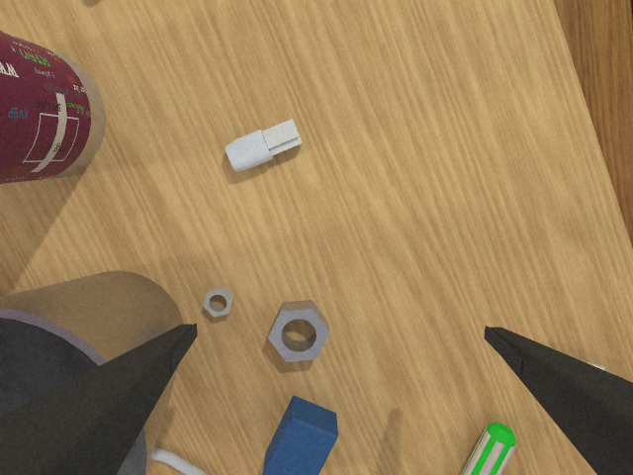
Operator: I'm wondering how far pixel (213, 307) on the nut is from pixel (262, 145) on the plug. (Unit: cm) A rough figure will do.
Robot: About 8 cm.
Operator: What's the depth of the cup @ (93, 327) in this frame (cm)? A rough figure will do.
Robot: About 15 cm.
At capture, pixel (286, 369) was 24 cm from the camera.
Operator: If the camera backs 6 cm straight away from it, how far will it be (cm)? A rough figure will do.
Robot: 30 cm.
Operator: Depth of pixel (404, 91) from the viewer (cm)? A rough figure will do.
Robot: About 22 cm.
